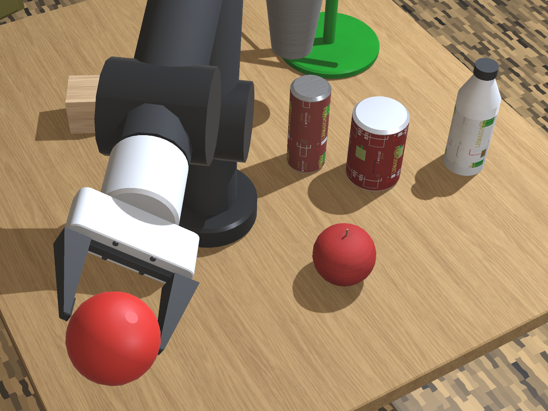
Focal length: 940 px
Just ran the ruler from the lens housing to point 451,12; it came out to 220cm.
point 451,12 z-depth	220cm
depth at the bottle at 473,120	103cm
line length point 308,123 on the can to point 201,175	15cm
